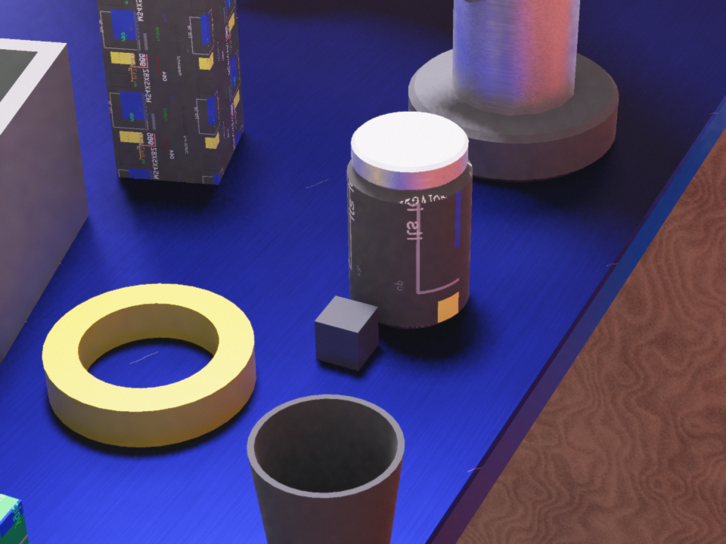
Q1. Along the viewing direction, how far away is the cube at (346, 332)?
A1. About 89 cm.

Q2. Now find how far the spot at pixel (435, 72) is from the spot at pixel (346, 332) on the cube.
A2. About 28.5 cm.

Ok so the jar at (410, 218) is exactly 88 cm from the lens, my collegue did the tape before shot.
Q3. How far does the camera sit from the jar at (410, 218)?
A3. 88 cm.

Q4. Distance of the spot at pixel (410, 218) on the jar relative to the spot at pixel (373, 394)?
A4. About 9.6 cm.

